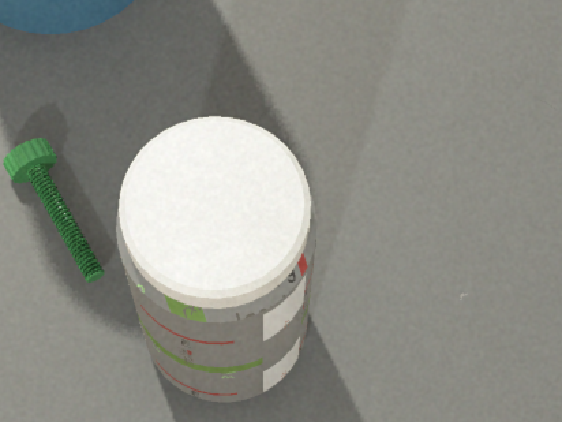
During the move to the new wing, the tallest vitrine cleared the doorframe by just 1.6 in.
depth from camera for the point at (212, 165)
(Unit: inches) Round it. 18
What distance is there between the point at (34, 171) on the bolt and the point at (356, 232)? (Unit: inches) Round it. 5
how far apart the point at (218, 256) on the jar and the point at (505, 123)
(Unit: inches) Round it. 8
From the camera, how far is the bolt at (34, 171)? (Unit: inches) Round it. 23
